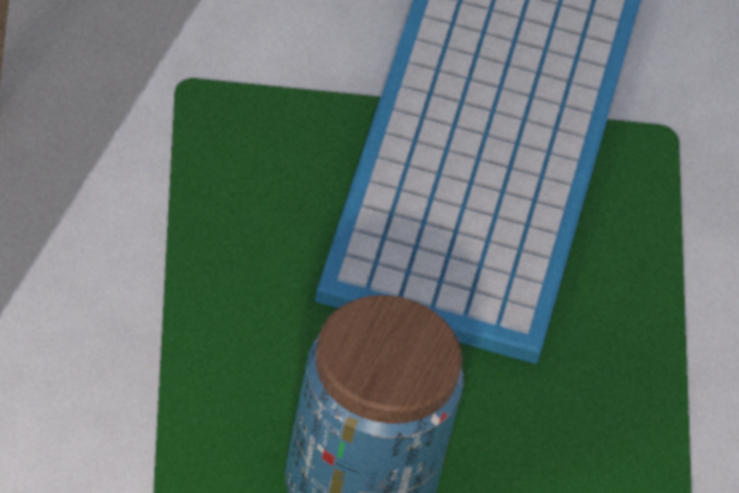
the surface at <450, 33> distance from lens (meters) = 2.7
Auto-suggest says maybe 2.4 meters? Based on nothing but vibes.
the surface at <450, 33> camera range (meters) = 2.7
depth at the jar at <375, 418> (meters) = 2.4
